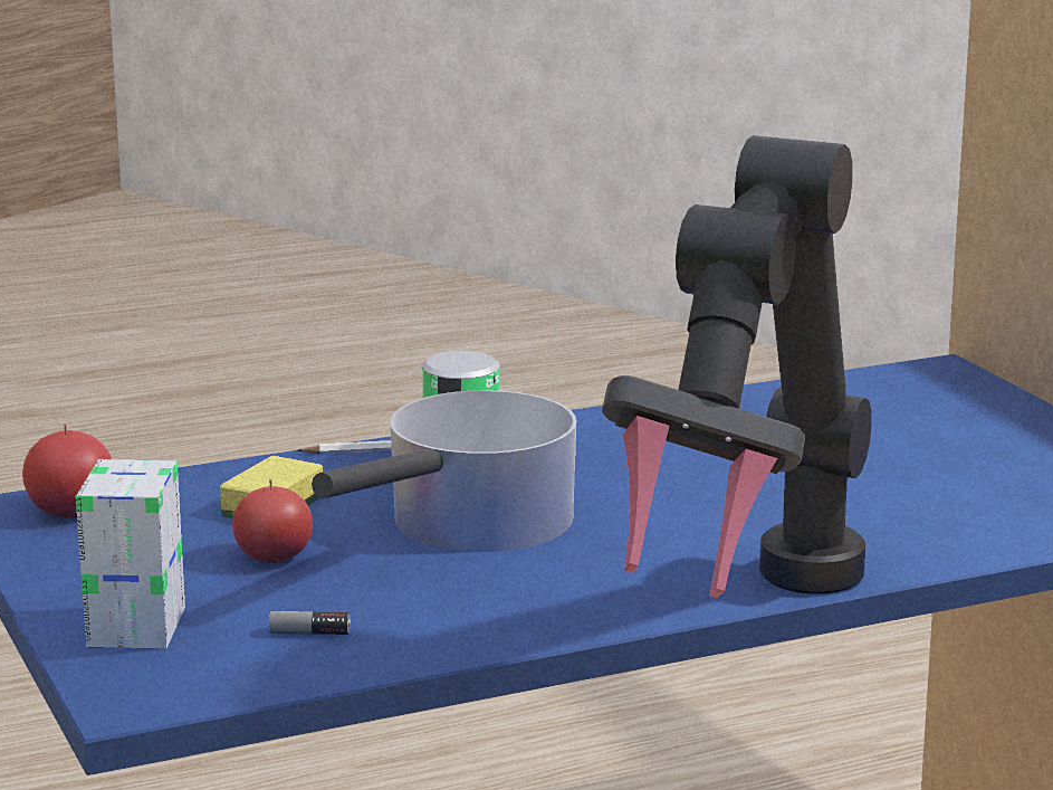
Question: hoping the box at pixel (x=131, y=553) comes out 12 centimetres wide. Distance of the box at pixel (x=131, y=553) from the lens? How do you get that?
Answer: Real size ≈ 8.6 cm
Edges: (81, 557), (181, 551)
Size in pixels = √((181 − 81)² + (557 − 551)²) = 100 px
Focal length ≈ 2420 px
Distance from the camera = focal length × real size ÷ size in pixels = 2420 × 8.6 ÷ 100 = 208.1 cm
